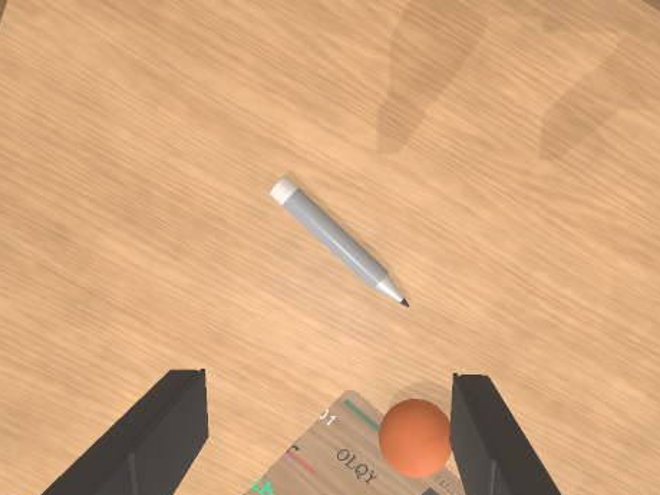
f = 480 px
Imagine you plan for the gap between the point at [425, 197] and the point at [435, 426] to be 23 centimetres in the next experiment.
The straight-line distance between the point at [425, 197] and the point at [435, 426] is 17 centimetres.
